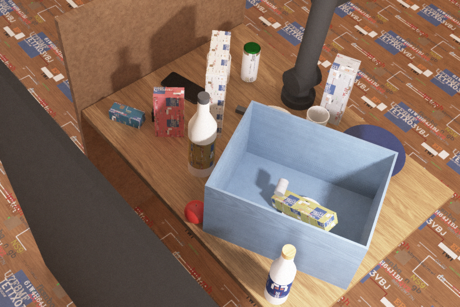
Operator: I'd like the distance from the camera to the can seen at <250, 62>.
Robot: The distance from the camera to the can seen at <250, 62> is 1.81 metres.
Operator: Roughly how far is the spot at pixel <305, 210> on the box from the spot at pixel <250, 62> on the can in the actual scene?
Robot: Measured point to point, the spot at pixel <305, 210> on the box and the spot at pixel <250, 62> on the can are 0.55 metres apart.
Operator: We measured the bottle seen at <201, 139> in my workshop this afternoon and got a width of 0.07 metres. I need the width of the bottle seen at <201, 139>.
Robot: The bottle seen at <201, 139> has a width of 0.07 metres.
